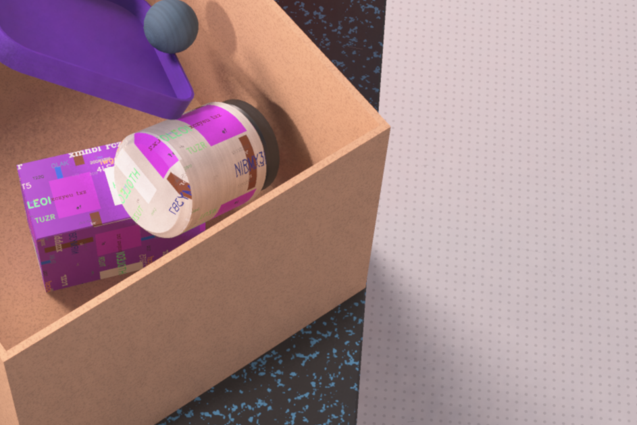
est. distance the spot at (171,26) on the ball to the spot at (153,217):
14 centimeters
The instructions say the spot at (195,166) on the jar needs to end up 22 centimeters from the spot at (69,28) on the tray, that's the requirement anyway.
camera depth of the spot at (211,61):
128 centimeters
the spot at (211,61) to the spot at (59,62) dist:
22 centimeters
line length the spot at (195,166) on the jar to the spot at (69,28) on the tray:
14 centimeters
